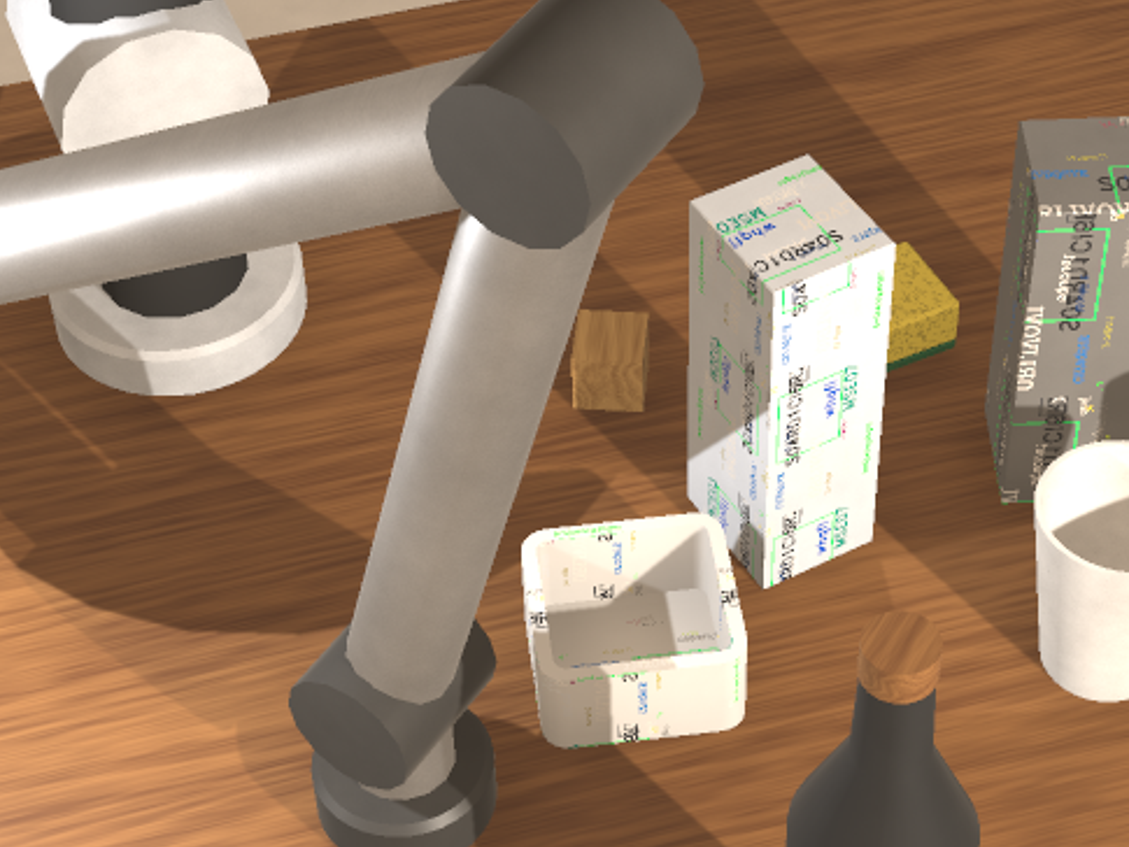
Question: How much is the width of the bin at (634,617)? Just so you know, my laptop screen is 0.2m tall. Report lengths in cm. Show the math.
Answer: Depth ≈ 131.3 cm
Edges: (530, 642), (741, 617)
Apparent size = √((741 − 530)² + (642 − 617)²) = 212 px
Focal length ≈ 2710 px
Physical size = depth × apparent size / focal length = 131.3 × 212 / 2710 = 10.3 cm
